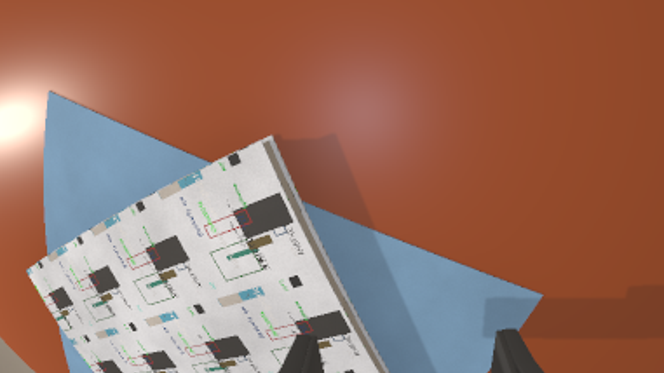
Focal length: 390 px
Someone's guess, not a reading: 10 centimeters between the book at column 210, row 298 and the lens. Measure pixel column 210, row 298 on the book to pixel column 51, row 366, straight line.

25.8 centimeters

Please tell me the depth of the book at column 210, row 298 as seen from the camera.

17.9 centimeters

